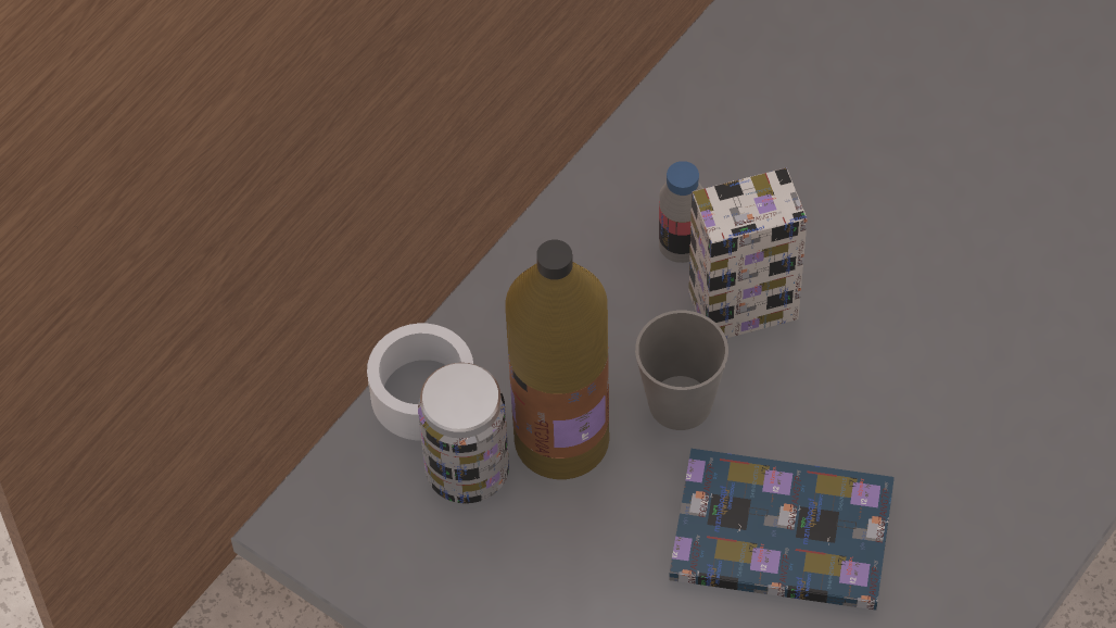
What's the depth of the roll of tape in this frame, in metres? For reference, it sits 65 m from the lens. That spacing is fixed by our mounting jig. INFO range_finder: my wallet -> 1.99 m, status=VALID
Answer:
About 2.82 m, going by the photo. Is 65 m a typo?
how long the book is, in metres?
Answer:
0.19 m
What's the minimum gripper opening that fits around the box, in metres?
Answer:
0.1 m
